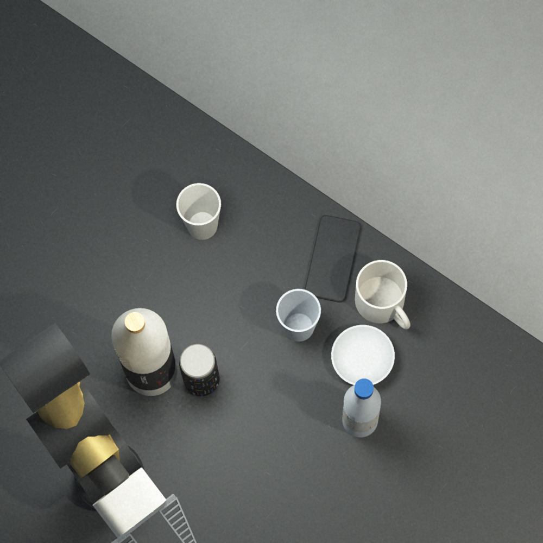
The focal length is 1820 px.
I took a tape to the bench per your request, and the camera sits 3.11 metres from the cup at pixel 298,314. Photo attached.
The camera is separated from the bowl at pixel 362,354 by 3.09 metres.
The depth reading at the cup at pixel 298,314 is 3.11 metres.
